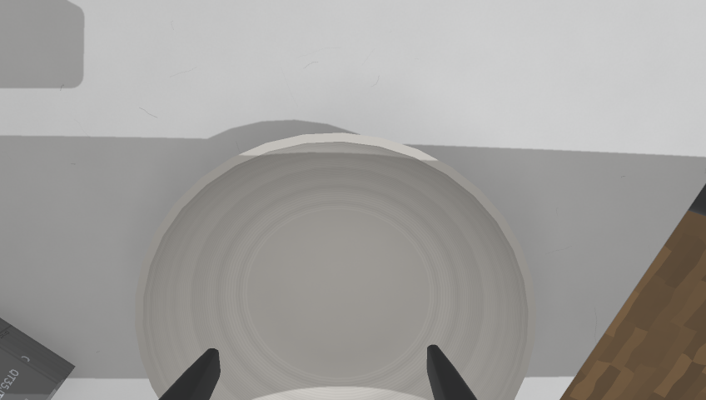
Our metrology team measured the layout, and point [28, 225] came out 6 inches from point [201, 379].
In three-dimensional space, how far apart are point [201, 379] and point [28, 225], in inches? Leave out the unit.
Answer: 6
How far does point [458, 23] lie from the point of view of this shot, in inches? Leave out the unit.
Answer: 7.7
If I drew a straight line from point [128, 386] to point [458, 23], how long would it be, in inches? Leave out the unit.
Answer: 10.2
